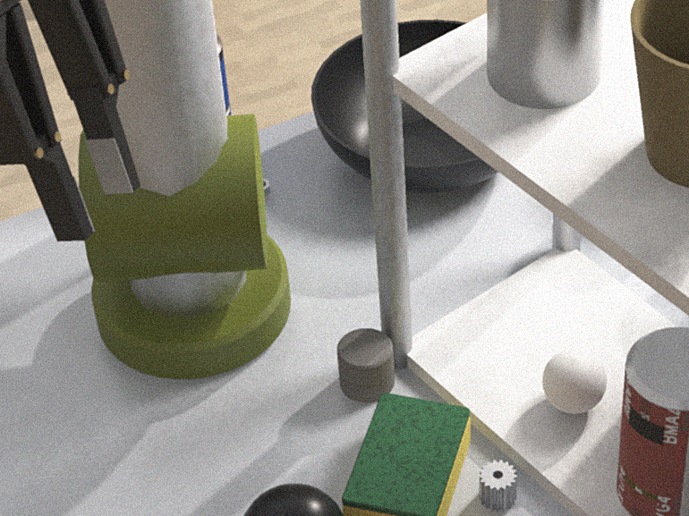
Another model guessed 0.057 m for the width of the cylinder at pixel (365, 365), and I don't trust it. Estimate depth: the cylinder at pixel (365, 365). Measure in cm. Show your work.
Actual span ~ 3.6 cm
Edges: (339, 367), (393, 363)
Span in pixels = sqrt((393 - 339)**2 + (367 - 363)**2) = 54 px
Focal length ~ 1770 px
Distance from the camera = focal length * actual span / span in pixels = 1770 * 3.6 / 54 = 118.0 cm
